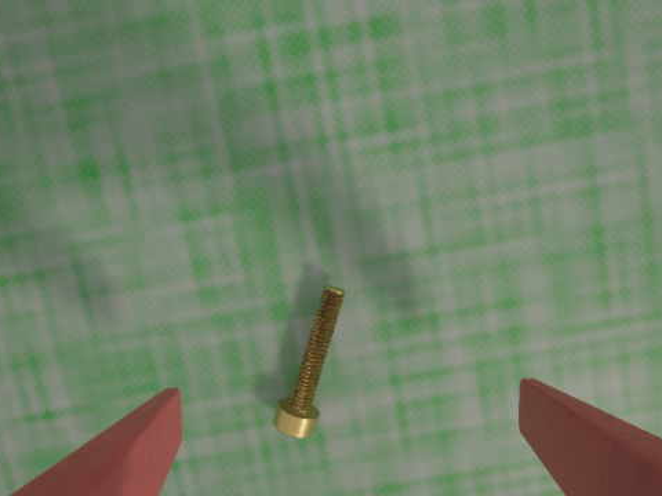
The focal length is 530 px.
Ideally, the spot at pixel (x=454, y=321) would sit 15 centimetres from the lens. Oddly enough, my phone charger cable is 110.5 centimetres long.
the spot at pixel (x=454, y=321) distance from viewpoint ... 14.4 centimetres
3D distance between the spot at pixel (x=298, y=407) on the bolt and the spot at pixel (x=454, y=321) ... 4.7 centimetres
